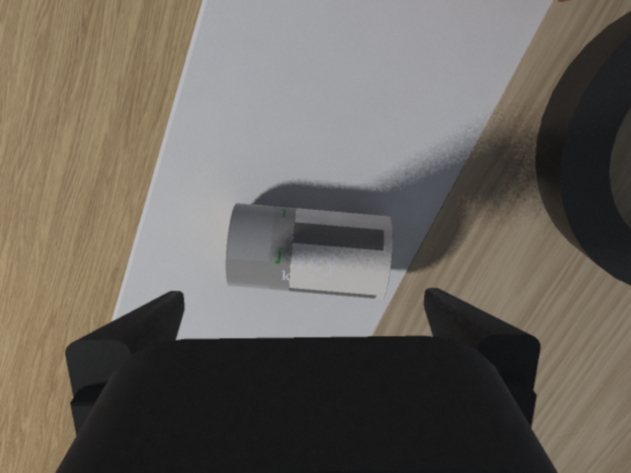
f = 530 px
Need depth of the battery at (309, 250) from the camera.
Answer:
192 millimeters
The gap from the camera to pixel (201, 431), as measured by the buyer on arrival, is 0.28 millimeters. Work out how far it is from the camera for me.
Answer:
Roughly 80 millimeters. The 0.28 millimeters figure must have the wrong number or unit.
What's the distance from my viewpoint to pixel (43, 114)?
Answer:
818 millimeters
